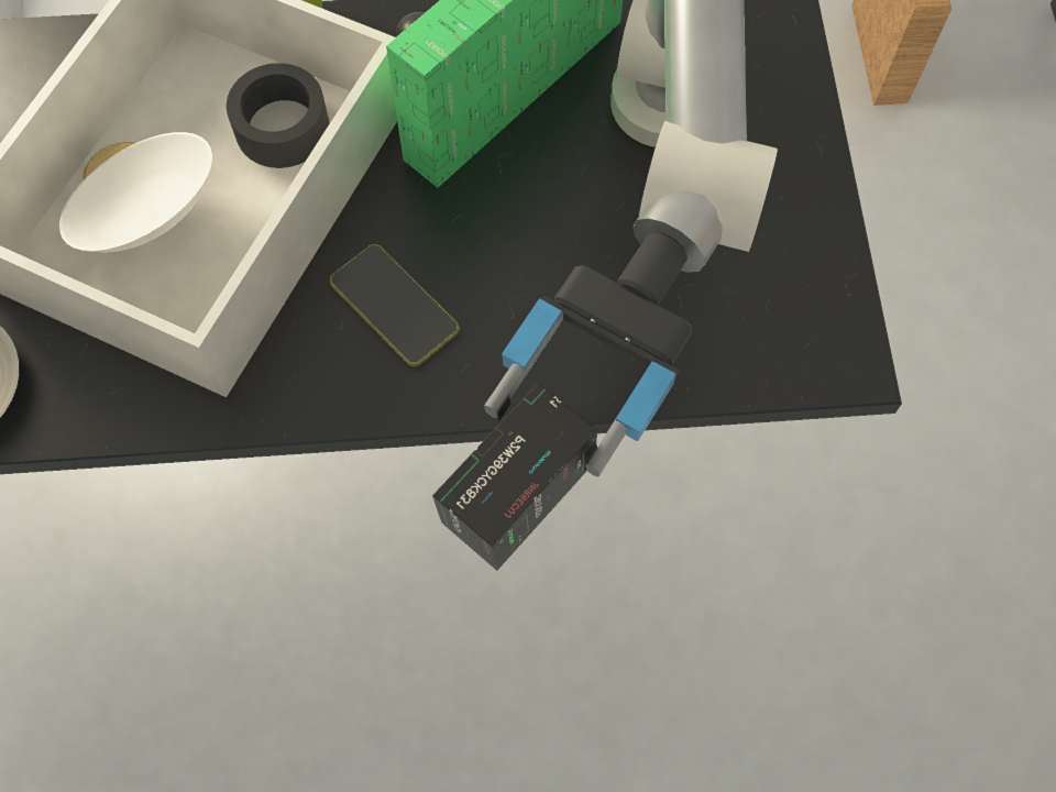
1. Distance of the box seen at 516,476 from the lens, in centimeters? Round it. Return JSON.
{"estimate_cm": 100}
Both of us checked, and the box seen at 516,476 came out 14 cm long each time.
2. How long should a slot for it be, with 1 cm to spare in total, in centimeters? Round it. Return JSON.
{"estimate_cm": 15}
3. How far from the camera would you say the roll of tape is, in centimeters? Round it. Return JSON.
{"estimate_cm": 146}
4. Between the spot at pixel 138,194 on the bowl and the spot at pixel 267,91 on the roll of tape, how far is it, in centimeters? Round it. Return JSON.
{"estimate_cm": 20}
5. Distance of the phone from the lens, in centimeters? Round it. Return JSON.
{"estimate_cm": 137}
